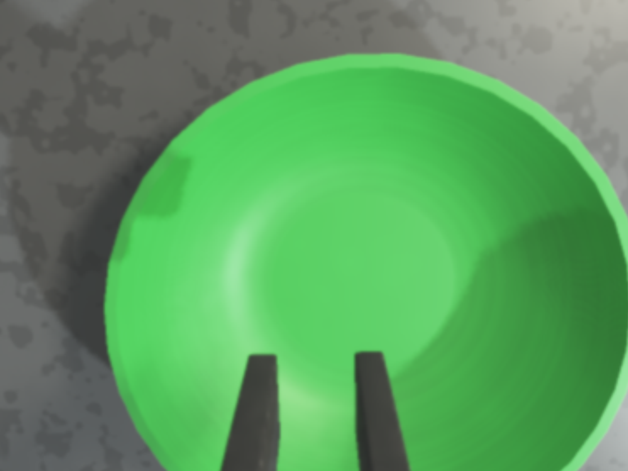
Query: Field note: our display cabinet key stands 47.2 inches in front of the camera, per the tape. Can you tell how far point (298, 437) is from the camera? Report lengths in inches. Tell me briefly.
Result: Approximately 7.8 inches.
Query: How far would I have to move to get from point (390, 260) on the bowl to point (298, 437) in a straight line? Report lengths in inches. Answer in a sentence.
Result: I get 2.5 inches.
